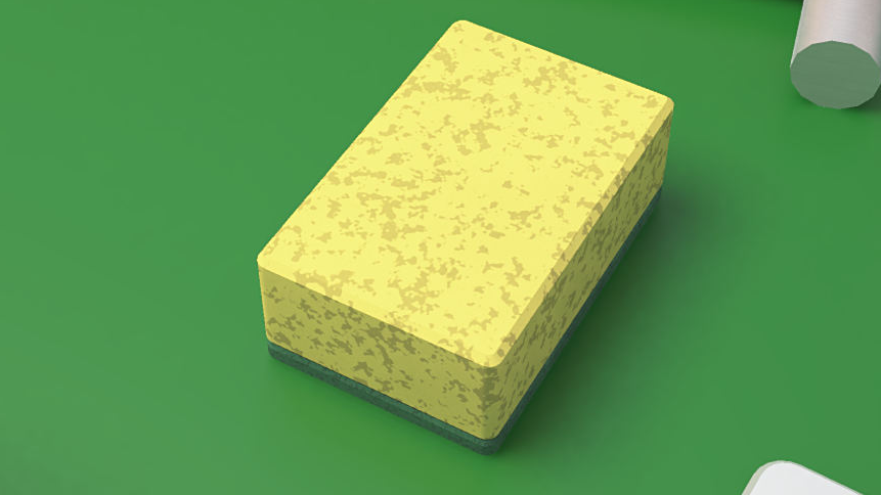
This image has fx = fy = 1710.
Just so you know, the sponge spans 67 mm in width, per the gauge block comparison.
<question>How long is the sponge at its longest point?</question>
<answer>approximately 96 mm</answer>
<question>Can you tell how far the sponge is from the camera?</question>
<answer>approximately 372 mm</answer>
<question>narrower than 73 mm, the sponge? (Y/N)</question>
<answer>Y</answer>
